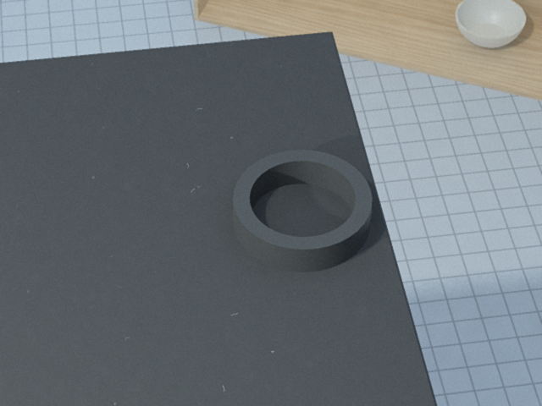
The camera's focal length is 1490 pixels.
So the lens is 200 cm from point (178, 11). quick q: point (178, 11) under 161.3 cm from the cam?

no

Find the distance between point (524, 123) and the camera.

184.9 cm

